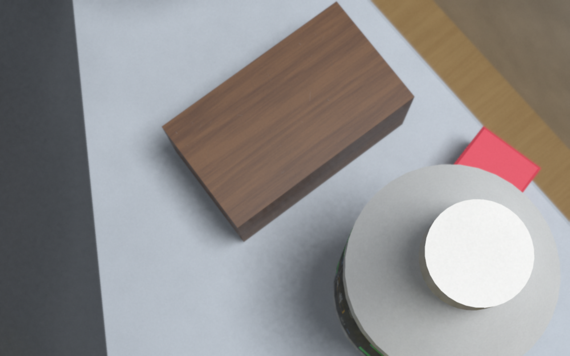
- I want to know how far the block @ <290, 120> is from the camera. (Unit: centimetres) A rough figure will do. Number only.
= 36
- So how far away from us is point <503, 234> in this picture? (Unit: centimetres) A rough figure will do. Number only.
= 25
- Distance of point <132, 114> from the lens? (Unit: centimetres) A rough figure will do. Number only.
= 40
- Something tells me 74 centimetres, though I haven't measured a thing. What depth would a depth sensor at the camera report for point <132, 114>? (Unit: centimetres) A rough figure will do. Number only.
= 40
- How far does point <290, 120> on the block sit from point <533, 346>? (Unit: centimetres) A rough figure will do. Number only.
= 14
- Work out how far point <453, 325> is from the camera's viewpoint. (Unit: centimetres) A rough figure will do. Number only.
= 27
